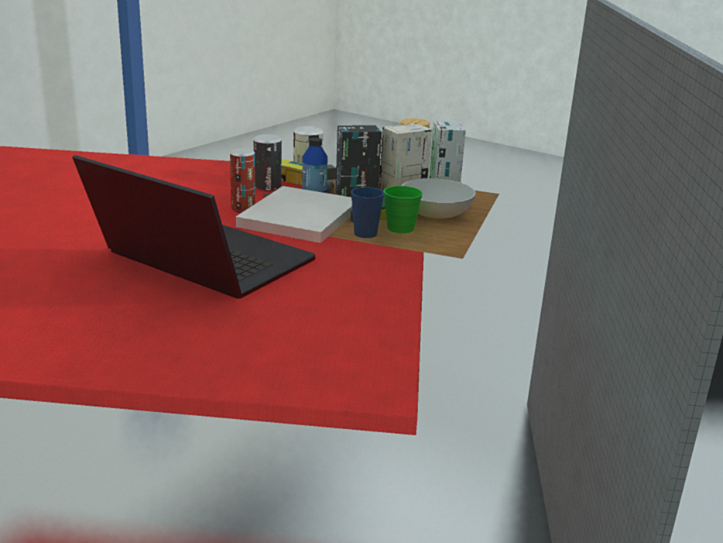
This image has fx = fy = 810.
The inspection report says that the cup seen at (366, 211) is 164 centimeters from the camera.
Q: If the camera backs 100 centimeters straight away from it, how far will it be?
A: It works out to 264 centimeters.
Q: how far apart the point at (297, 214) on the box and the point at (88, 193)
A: I get 44 centimeters.
